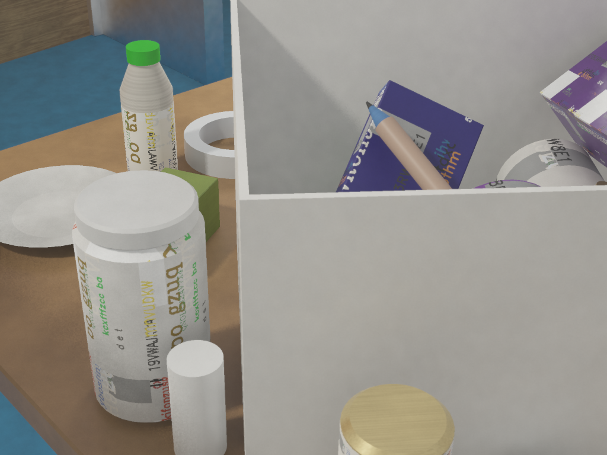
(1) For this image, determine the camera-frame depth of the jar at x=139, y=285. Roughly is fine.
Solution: Approximately 52 centimeters.
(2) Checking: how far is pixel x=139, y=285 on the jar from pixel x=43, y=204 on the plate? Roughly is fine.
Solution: That's roughly 33 centimeters.
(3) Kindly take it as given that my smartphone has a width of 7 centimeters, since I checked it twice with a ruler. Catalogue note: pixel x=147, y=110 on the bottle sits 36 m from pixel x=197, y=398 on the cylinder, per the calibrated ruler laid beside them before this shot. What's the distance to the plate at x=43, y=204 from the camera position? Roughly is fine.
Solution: It's 82 centimeters away.
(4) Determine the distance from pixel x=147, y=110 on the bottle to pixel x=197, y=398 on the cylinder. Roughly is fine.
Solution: Roughly 36 centimeters. The 36 m figure must have the wrong number or unit.
